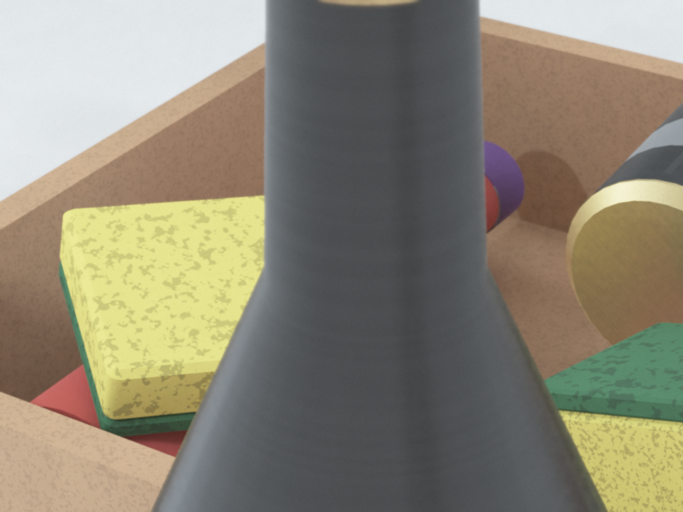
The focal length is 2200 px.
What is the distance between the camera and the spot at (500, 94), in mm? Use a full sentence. The distance between the lens and the spot at (500, 94) is 800 millimetres.
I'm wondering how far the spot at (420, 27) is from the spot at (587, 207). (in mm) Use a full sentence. A straight line from the spot at (587, 207) to the spot at (420, 27) would be 339 millimetres long.
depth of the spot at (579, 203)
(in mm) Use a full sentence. Seen from the camera, the spot at (579, 203) lies at a depth of 801 millimetres.
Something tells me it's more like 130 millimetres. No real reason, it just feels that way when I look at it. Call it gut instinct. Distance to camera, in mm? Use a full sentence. The spot at (579, 203) sits 801 millimetres from the camera.
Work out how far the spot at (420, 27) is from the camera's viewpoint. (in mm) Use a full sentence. Measured from the camera, the spot at (420, 27) is 282 millimetres away.
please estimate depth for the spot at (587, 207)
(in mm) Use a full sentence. Seen from the camera, the spot at (587, 207) lies at a depth of 615 millimetres.
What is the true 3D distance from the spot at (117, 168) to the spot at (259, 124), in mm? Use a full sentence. Measured in 3D, the distance from the spot at (117, 168) to the spot at (259, 124) is 81 millimetres.
